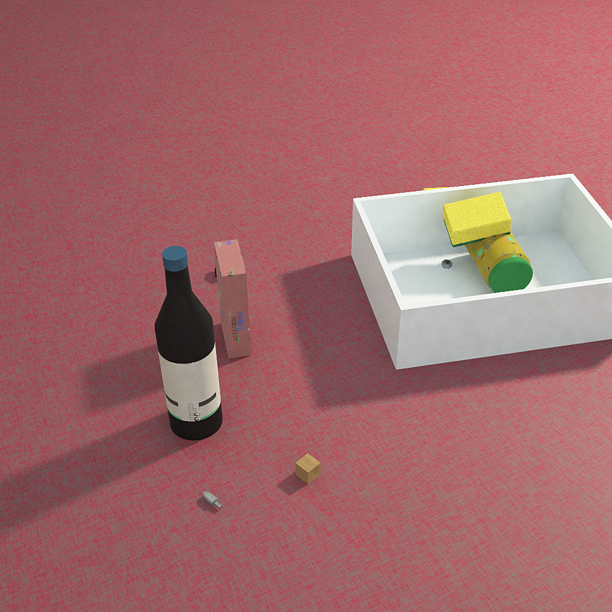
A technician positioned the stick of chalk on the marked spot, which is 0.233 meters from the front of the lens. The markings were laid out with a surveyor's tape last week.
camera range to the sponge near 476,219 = 1.441 meters
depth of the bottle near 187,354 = 1.115 meters
